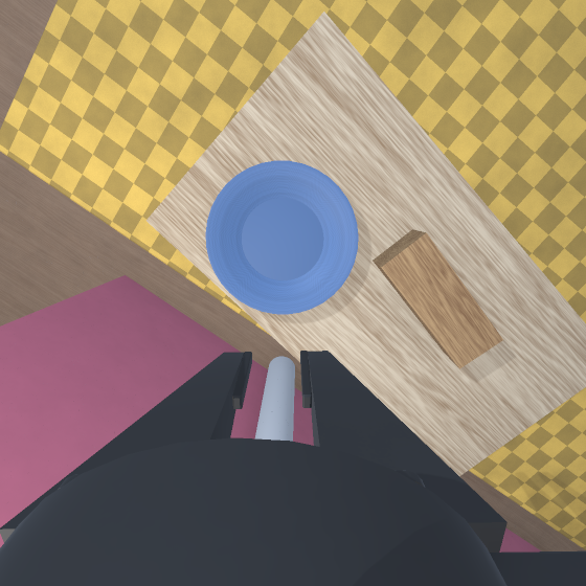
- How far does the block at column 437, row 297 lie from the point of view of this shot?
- 13.7 inches
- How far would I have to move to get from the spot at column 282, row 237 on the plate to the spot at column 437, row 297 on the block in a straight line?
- 7.1 inches
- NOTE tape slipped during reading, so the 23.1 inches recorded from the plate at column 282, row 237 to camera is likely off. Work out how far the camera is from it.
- 14.7 inches
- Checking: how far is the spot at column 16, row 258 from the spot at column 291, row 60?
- 44.6 inches
